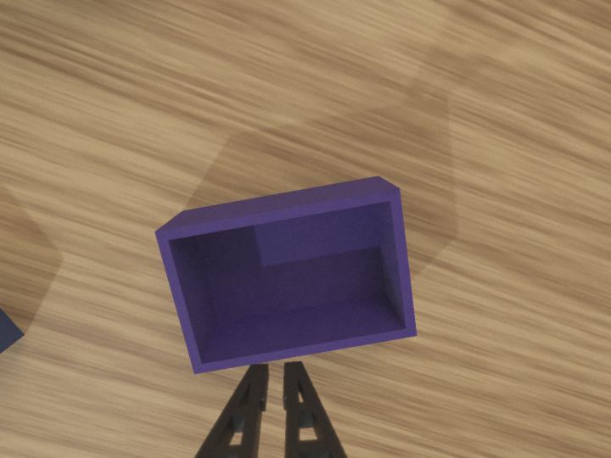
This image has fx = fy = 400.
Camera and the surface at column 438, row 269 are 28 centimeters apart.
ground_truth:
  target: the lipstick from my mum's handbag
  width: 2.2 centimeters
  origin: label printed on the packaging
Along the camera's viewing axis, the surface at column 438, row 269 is 28 centimeters out.
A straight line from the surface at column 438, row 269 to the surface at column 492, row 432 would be 14.7 centimeters long.
